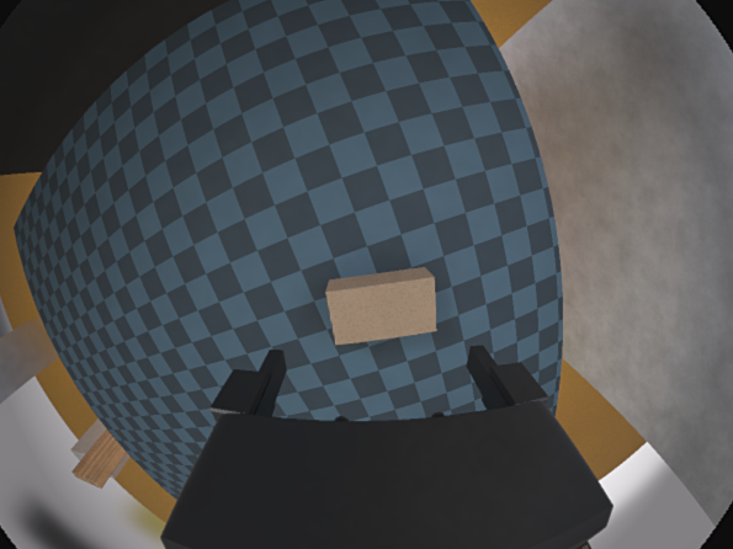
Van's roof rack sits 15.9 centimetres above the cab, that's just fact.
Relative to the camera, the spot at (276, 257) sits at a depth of 24.1 centimetres.
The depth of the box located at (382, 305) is 22 centimetres.
